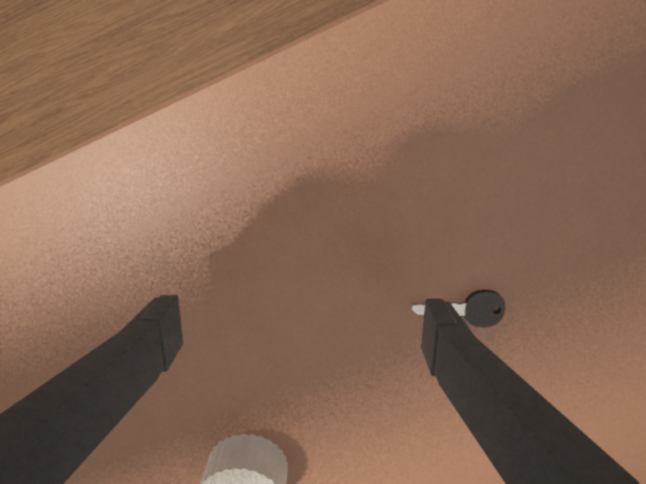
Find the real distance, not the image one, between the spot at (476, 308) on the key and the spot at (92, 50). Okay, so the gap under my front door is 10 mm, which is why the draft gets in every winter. 855 mm
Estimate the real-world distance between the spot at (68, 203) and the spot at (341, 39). 138 mm
